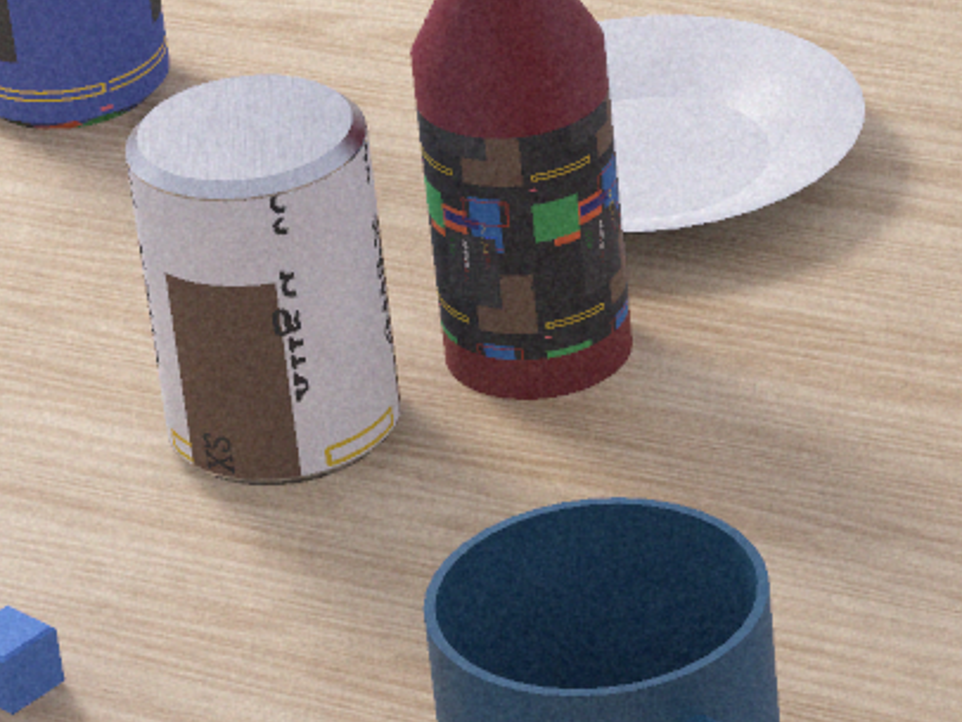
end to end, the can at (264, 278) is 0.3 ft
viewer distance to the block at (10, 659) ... 3.3 ft.
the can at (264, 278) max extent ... 0.3 ft.
